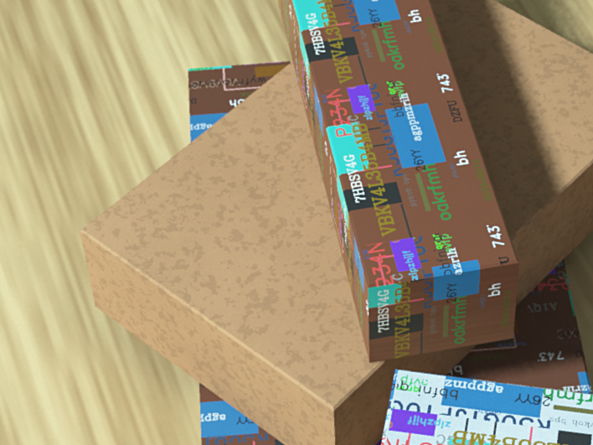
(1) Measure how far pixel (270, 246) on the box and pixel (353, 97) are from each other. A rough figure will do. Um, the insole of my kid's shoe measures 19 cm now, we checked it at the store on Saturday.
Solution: 6 cm
